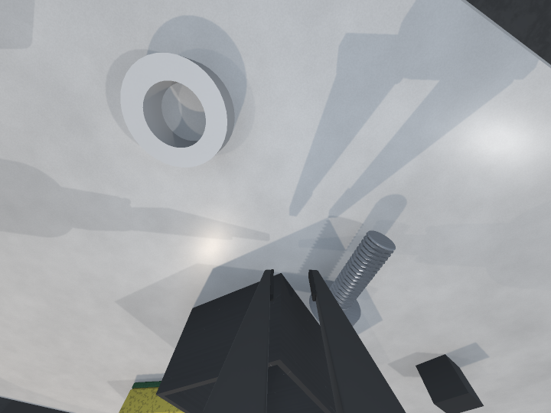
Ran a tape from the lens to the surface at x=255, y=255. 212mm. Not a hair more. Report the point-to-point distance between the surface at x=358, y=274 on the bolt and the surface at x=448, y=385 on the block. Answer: About 218mm
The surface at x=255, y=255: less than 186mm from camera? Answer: No
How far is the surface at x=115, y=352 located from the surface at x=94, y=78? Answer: About 337mm
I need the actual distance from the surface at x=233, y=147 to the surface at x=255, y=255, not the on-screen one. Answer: About 104mm
